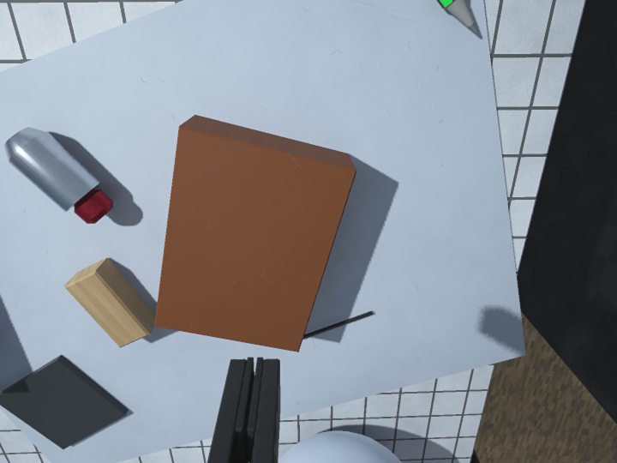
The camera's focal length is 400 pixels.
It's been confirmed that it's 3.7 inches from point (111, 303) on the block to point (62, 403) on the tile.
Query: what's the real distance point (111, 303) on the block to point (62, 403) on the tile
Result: 3.7 inches
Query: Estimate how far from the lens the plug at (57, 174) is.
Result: 6.5 inches
